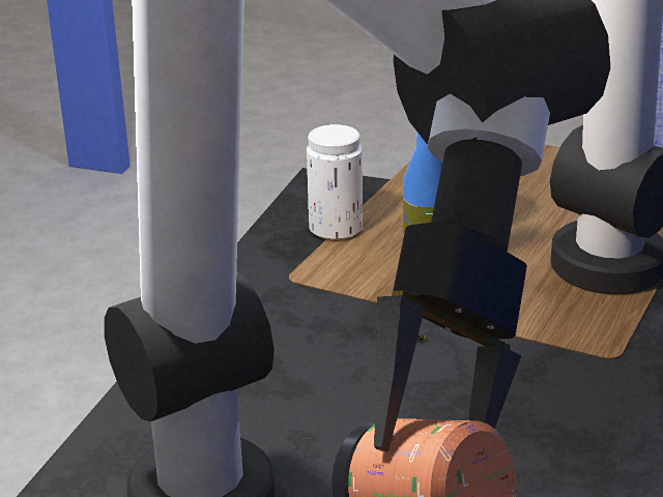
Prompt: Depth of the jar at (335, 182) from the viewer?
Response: Around 61.6 inches.

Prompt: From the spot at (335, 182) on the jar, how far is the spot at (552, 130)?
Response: ~79.9 inches

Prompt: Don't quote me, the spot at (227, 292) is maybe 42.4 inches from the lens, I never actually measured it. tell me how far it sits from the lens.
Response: Approximately 40.1 inches.

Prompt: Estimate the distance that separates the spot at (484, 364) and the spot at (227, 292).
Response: roughly 10.5 inches

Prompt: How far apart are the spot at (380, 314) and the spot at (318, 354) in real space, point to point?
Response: About 24 inches apart.

